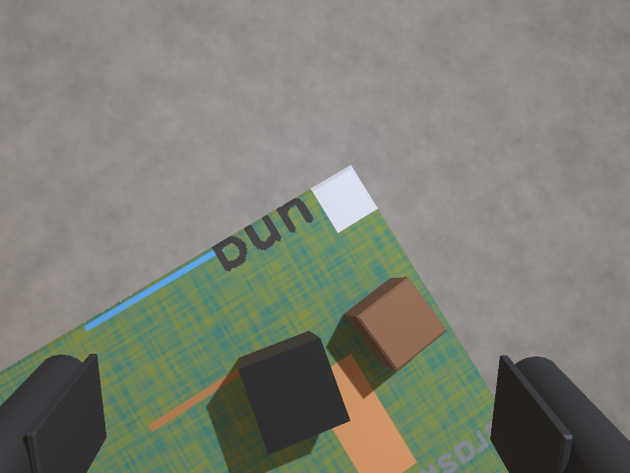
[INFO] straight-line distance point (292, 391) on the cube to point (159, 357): 2.7 inches.
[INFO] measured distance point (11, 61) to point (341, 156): 25.5 inches.
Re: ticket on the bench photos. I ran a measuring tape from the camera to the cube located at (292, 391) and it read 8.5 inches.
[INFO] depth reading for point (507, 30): 45.5 inches.
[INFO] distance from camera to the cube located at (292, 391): 8.5 inches.
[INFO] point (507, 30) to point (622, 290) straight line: 24.6 inches.
